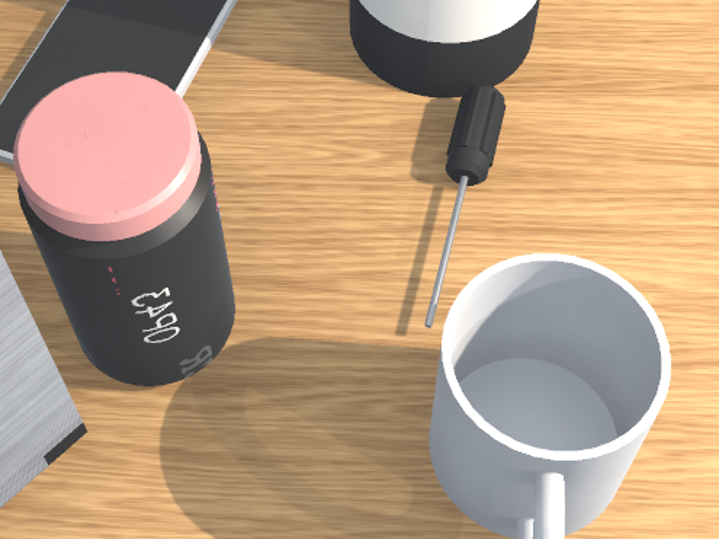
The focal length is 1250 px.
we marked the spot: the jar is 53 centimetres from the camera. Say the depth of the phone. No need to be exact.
79 centimetres
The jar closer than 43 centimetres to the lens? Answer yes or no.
no
